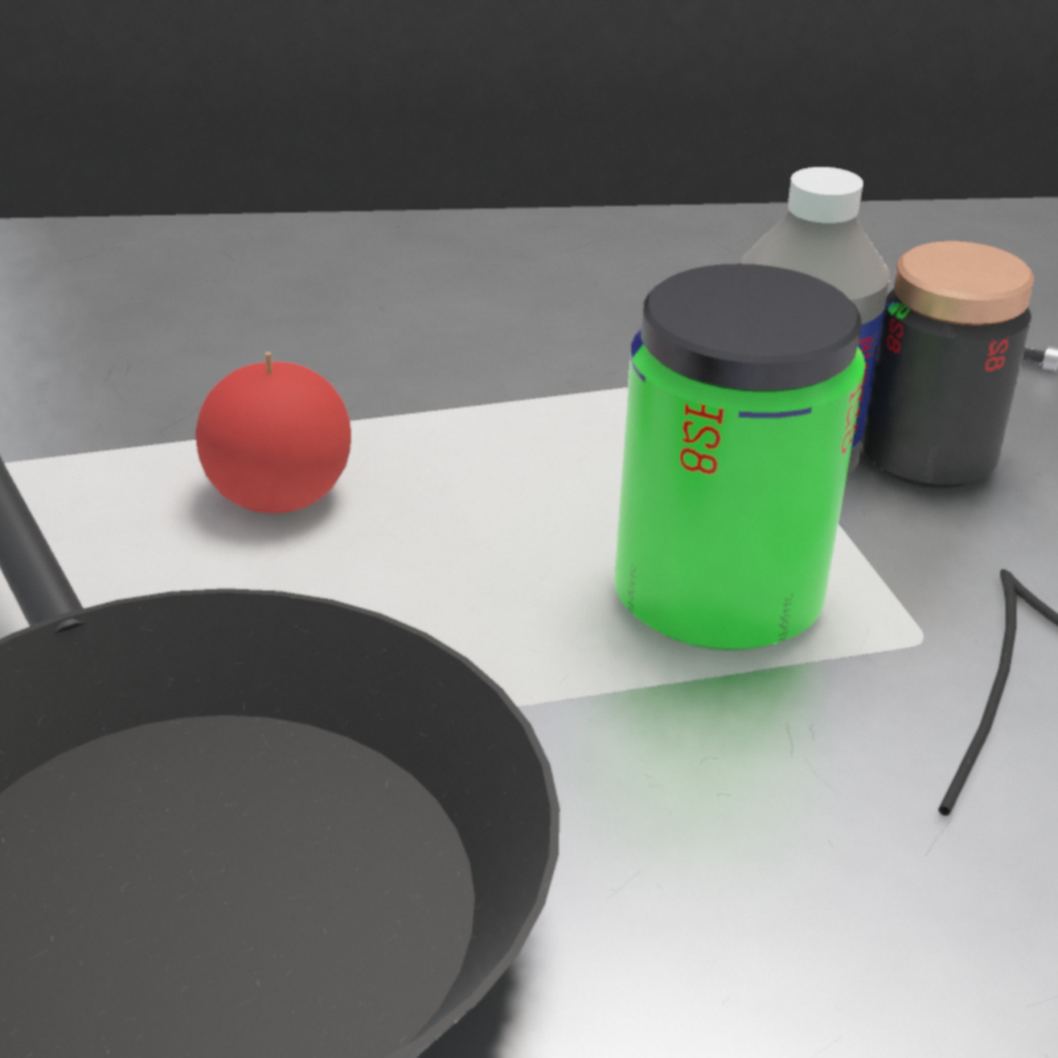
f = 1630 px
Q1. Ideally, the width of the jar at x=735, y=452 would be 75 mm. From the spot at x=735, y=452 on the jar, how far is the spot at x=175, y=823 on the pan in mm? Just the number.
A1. 244

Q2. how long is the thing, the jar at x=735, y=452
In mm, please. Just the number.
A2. 152

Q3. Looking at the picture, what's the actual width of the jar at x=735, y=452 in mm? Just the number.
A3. 84

